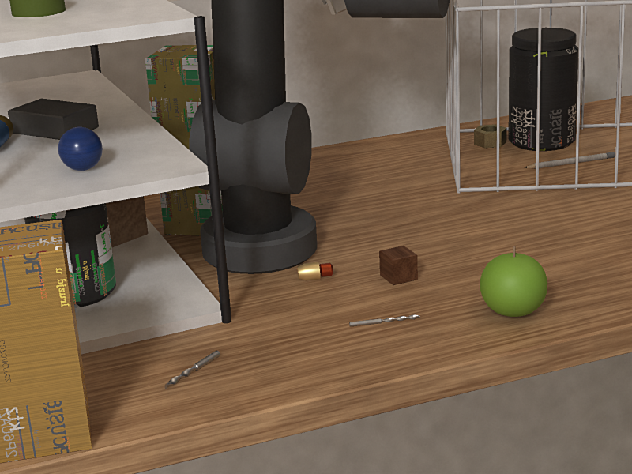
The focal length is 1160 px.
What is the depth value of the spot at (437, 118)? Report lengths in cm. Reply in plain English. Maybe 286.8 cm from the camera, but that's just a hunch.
The camera is separated from the spot at (437, 118) by 176.5 cm.
